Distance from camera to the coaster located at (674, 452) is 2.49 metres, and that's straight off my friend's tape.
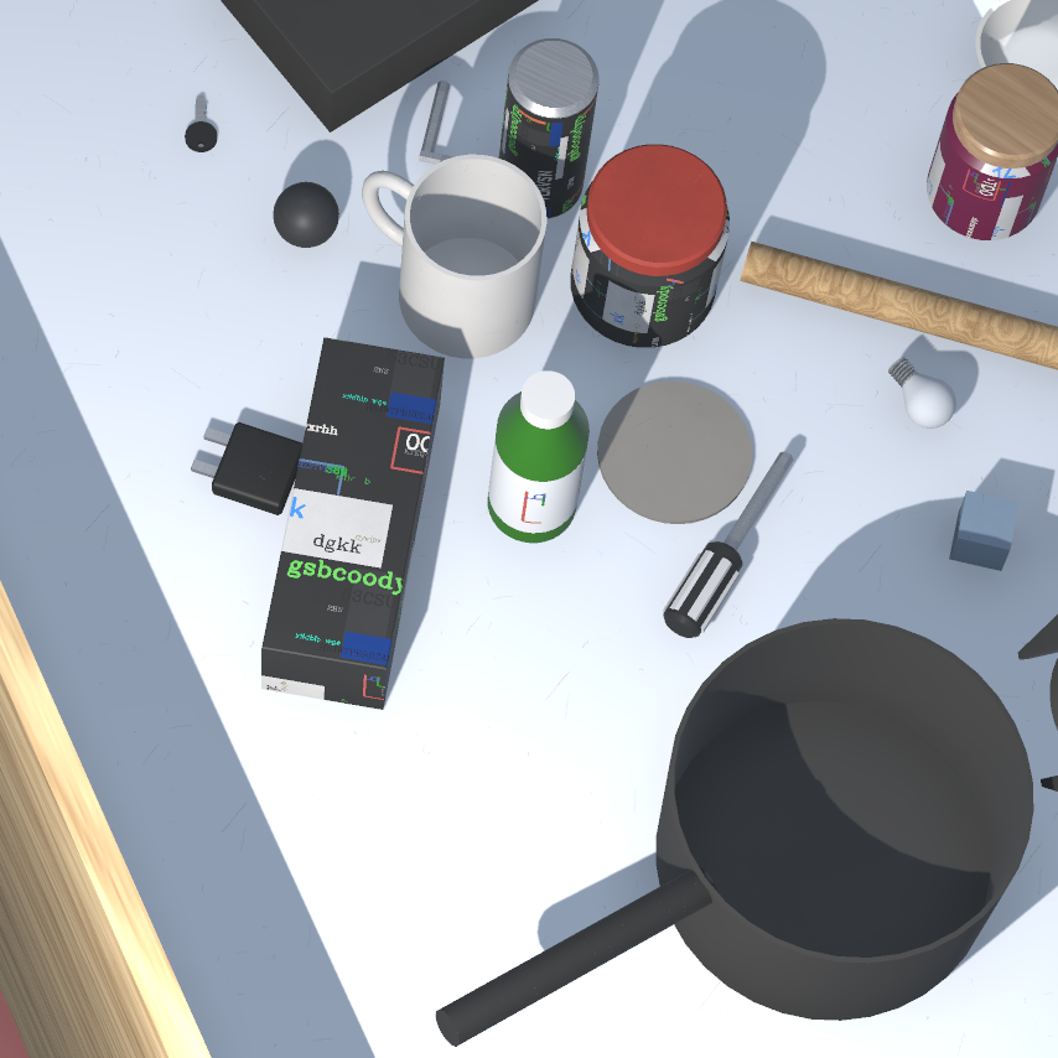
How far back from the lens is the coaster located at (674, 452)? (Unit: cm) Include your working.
Distance = 249.0 cm (given)
No estimate is needed, so the answer is 249.0 cm.
